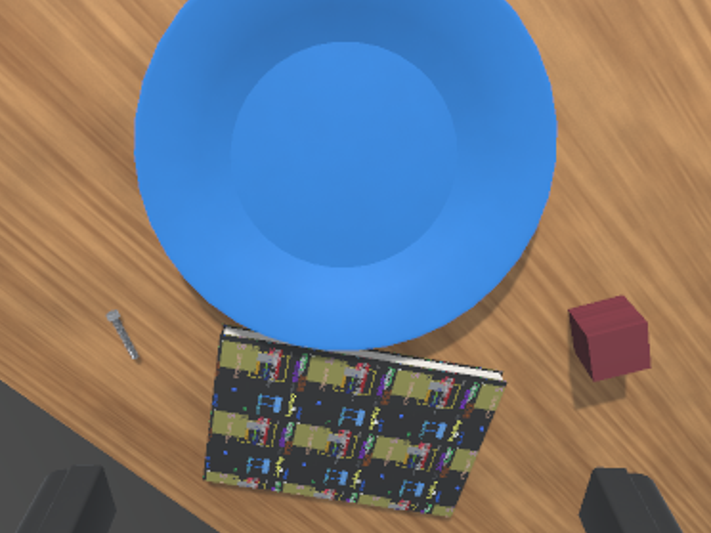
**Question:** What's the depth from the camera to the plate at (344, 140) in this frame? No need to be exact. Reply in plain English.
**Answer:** 33 cm or so.

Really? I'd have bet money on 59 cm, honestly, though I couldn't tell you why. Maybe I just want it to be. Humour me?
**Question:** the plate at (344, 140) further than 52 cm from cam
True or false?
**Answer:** False

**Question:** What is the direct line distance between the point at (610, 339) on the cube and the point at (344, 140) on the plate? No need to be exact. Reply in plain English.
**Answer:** That's roughly 19 cm.

